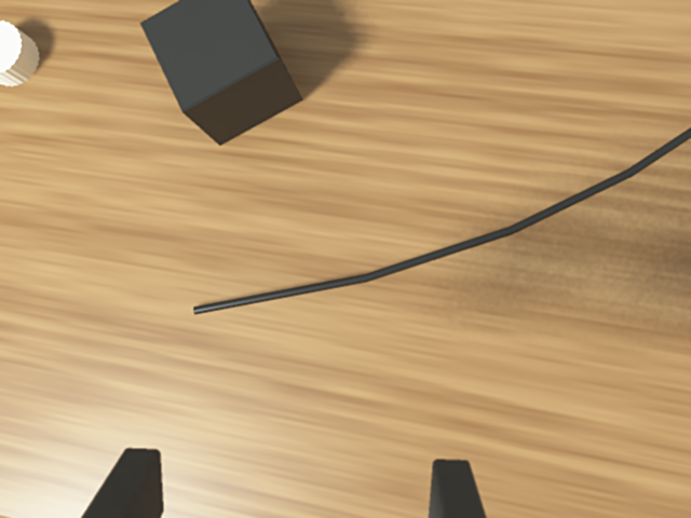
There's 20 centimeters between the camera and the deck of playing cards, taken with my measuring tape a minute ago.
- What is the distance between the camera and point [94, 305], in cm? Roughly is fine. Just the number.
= 27
